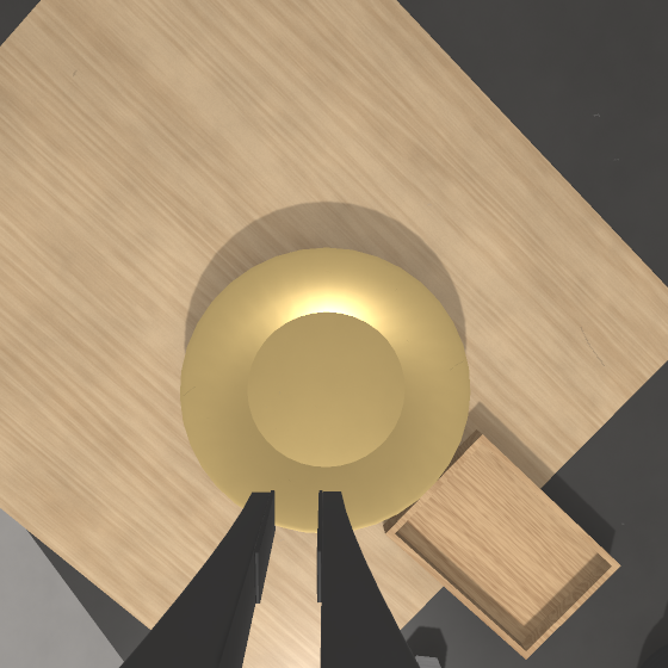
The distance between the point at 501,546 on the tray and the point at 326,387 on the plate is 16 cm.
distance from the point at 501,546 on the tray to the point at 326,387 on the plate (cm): 16
